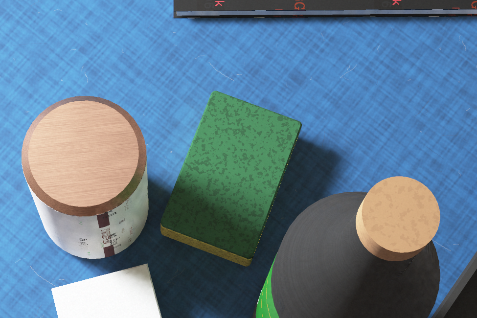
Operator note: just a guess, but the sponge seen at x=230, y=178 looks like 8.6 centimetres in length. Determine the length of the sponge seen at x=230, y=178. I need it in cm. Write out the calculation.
Distance: about 80.6 cm
Edge pixels: (202, 250), (256, 106)
Apparent size = sqrt((256 - 202)^2 + (250 - 106)^2) = 154 px
Focal length: about 1340 px
Real size = distance * apparent size / focal length = 80.6 * 154 / 1340 = 9.3 cm
